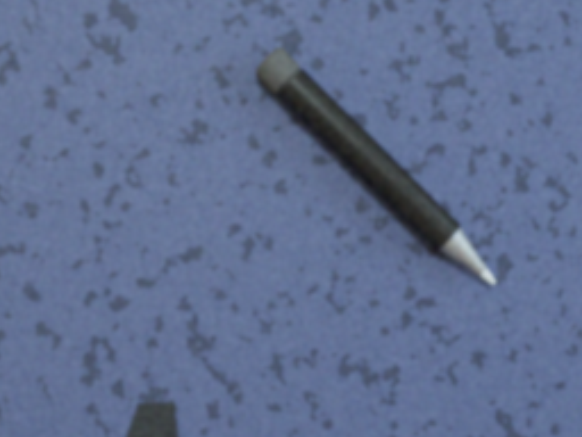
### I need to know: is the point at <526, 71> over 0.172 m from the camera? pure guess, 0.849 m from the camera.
Yep.

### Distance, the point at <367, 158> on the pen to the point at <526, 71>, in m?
It's about 0.058 m.

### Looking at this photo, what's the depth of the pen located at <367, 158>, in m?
It's roughly 0.228 m from the lens.

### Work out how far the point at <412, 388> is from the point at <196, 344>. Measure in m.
0.063 m or so.

